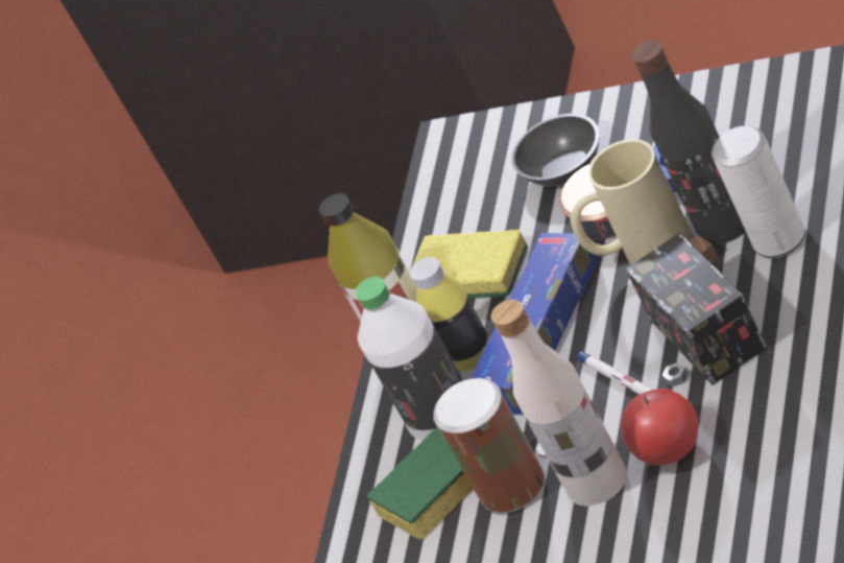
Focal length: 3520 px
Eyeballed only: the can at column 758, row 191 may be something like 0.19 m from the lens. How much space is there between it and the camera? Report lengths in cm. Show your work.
True span ≈ 5.2 cm
Opposite edges: (734, 203), (784, 181)
Apparent span = √((784 − 734)² + (203 − 181)²) = 55 px
Distance from the camera = focal length × true span ÷ apparent span = 3520 × 5.2 ÷ 55 = 332.8 cm
